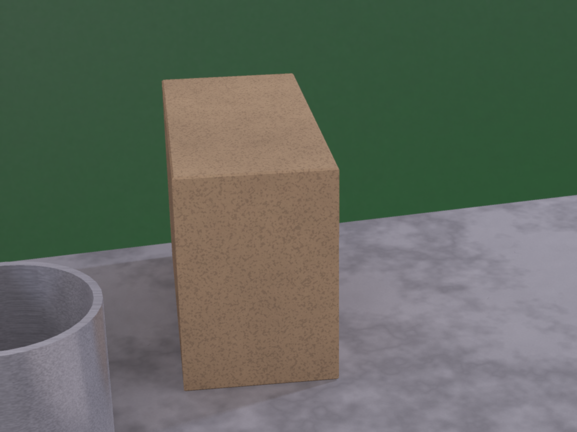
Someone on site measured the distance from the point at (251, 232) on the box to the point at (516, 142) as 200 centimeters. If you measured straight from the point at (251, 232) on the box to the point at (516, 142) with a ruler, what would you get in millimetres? 2000
